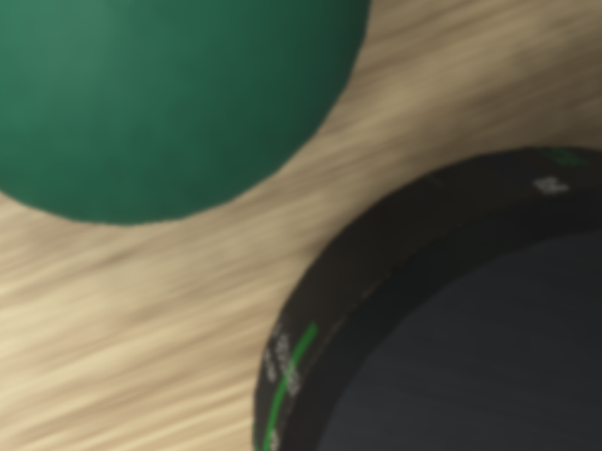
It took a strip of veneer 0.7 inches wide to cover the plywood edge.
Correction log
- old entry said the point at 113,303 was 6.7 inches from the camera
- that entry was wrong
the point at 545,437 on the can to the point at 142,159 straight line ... 2.6 inches
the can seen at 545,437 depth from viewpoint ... 5.9 inches
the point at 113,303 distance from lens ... 6.9 inches
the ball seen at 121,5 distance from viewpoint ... 4.2 inches
